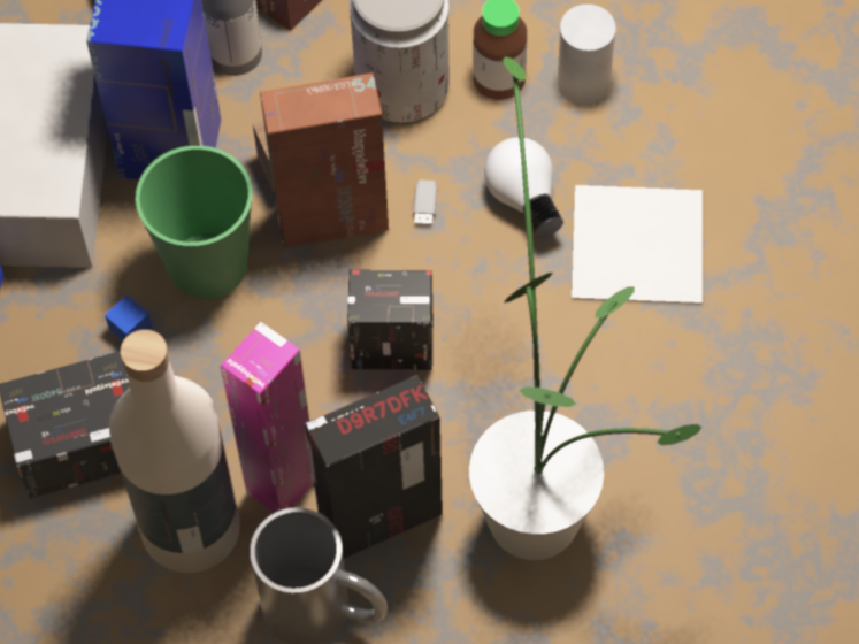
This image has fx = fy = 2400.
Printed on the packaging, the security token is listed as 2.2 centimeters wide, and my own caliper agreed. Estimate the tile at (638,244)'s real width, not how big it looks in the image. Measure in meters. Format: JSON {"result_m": 0.1}
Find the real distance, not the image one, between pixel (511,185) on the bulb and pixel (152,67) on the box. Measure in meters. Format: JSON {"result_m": 0.31}
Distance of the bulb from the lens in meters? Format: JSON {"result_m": 1.94}
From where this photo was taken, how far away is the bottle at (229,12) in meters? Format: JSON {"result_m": 1.96}
